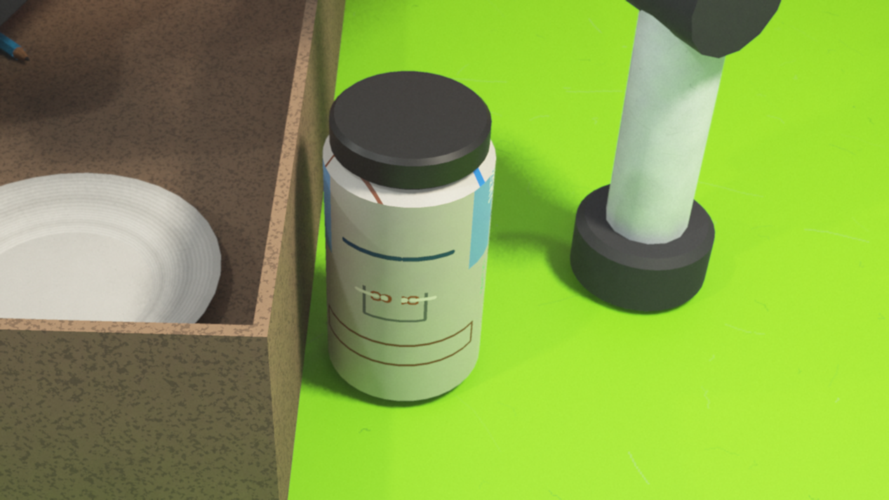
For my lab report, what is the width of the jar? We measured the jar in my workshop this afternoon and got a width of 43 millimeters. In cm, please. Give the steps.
Physical size ≈ 4.3 cm (as stated)
There's nothing to calculate: the width is 4.3 cm.
